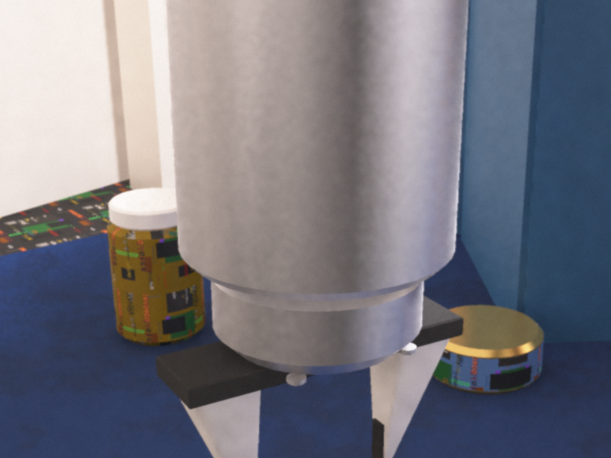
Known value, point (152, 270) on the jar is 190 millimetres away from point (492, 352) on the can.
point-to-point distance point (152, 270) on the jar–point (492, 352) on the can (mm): 190
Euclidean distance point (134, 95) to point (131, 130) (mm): 116
